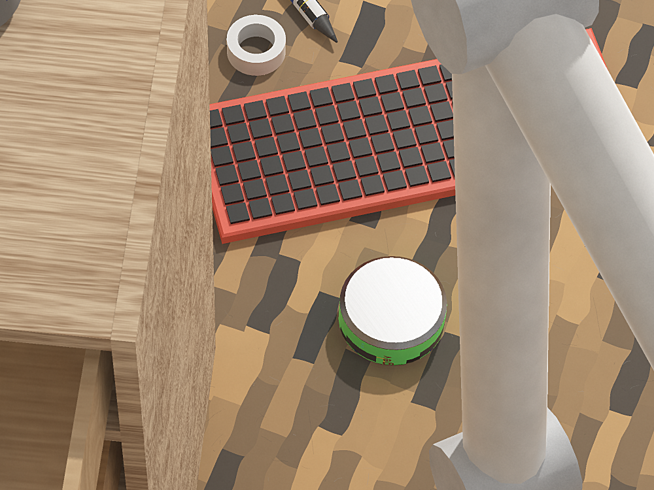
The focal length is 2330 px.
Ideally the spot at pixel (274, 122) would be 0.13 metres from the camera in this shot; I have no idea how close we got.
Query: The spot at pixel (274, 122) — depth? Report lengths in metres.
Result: 1.95 metres or so.
